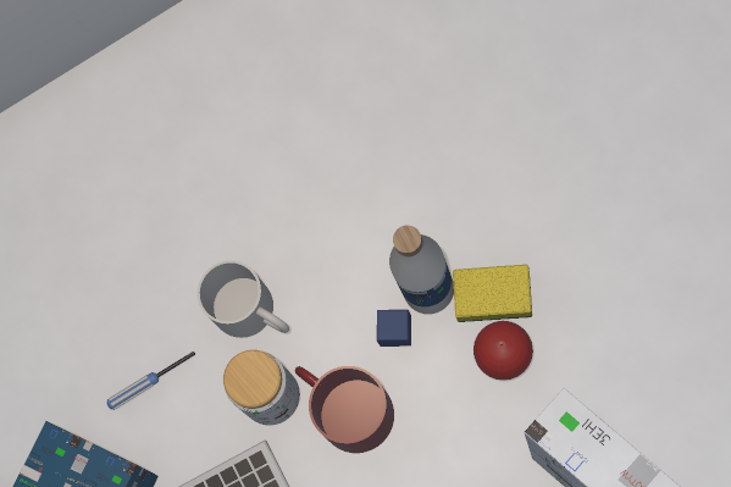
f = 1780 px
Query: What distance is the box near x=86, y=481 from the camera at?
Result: Approx. 2 meters.
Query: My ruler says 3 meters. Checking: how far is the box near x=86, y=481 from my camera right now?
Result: 3 meters.
